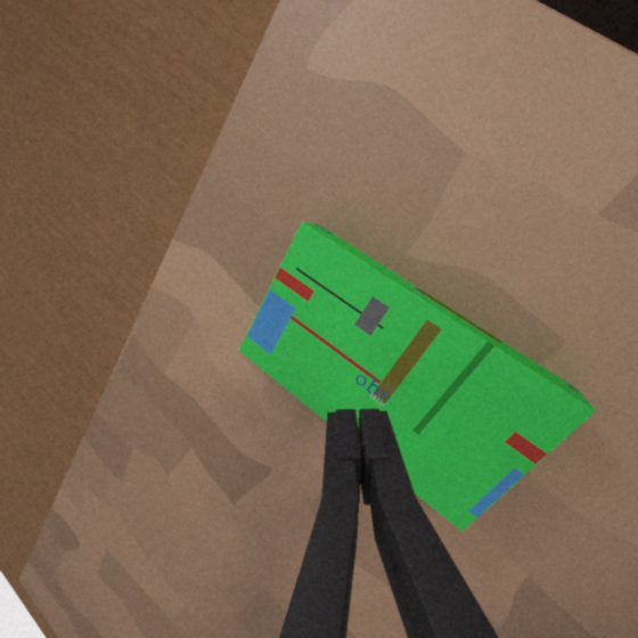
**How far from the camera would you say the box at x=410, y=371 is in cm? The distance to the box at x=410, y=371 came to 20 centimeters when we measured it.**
20

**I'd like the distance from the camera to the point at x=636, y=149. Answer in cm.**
16.5

